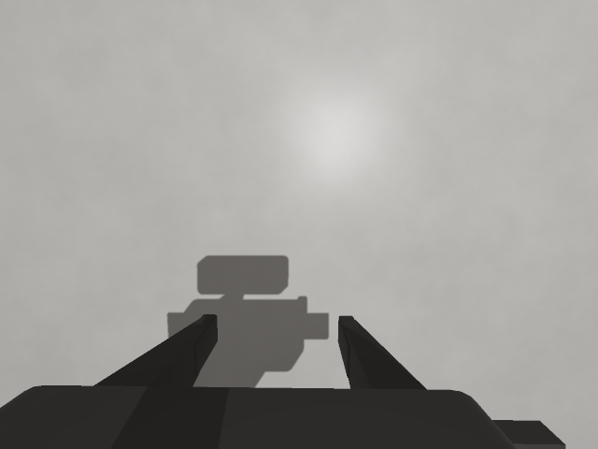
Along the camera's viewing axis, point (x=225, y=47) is 17.3 cm out.
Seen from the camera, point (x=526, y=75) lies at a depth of 17.9 cm.
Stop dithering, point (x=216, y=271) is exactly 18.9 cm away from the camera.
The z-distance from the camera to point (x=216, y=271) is 18.9 cm.
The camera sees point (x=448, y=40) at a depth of 17.6 cm.
